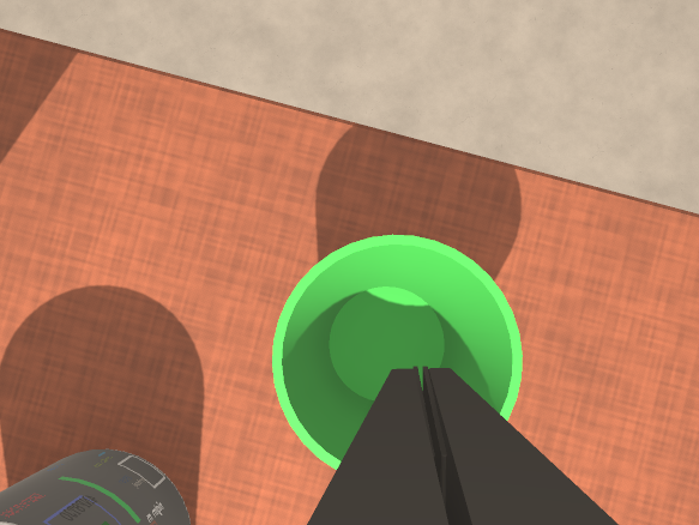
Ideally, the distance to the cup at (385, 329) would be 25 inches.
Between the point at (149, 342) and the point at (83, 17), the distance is 40 inches.
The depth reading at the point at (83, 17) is 46 inches.
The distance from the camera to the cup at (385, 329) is 12 inches.
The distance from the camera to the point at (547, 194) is 13 inches.
